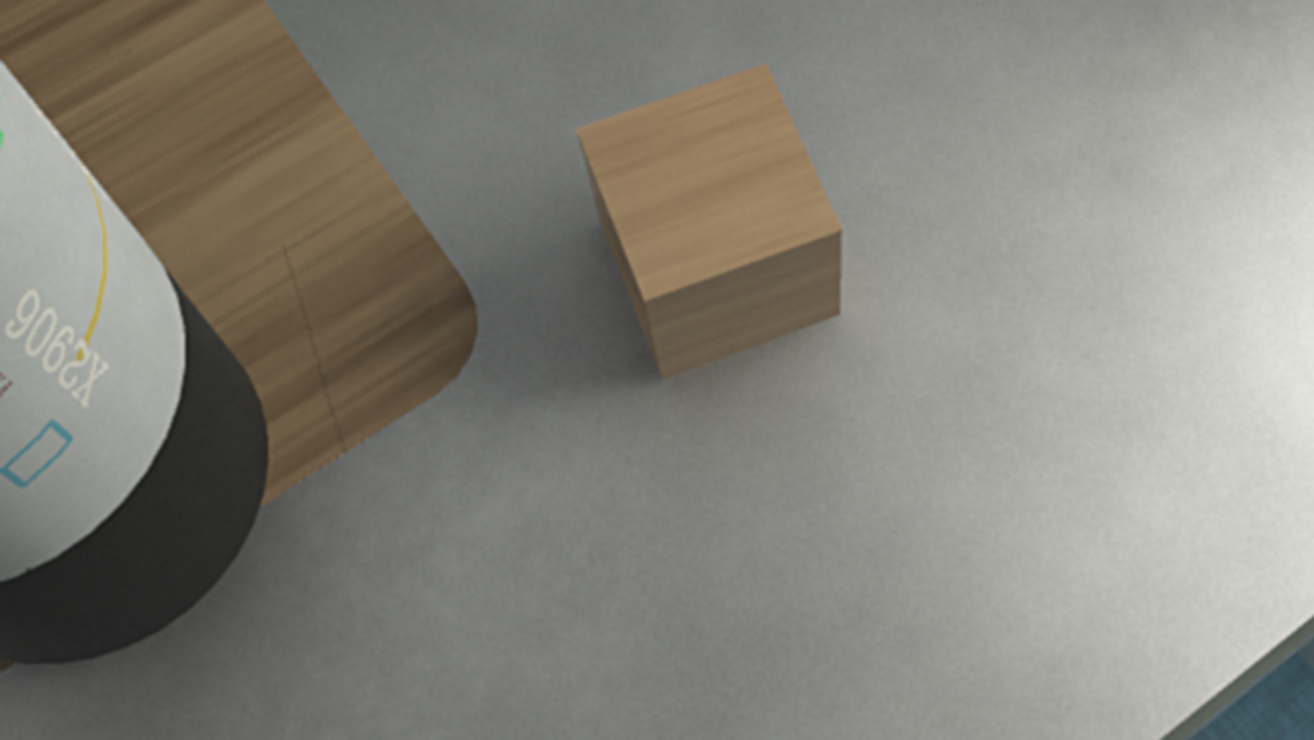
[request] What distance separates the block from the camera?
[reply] 0.258 metres
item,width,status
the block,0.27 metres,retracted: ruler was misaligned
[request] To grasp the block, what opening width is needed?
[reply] 0.032 metres
